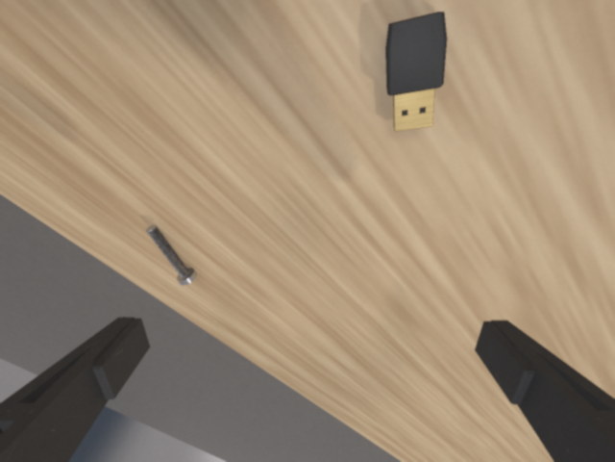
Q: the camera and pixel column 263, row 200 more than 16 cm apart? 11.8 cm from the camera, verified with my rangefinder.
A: no
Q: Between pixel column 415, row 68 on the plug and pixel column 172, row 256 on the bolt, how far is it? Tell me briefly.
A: Straight line: 13.5 cm.
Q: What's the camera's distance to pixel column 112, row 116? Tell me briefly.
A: 10.7 cm.
